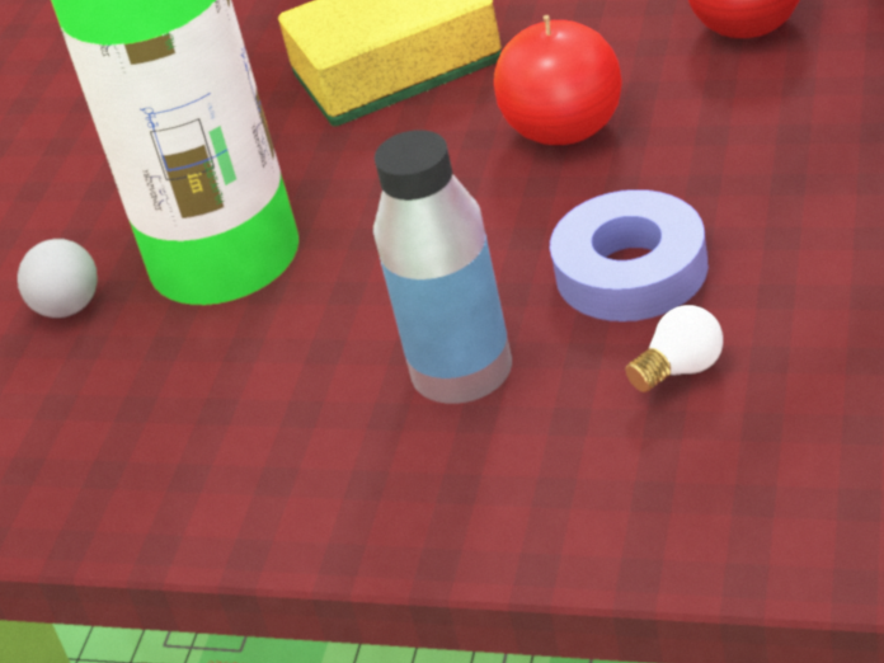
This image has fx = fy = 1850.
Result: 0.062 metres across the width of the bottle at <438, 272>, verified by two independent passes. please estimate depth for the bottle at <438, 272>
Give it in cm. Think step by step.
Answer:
True size ≈ 6.2 cm (as stated)
Edge pixels: (386, 279), (490, 253)
Apparent size = √((490 - 386)² + (279 - 253)²) = 107 px
Distance from the camera = focal length · true size / apparent size = 1850 · 6.2 / 107 = 107.2 cm
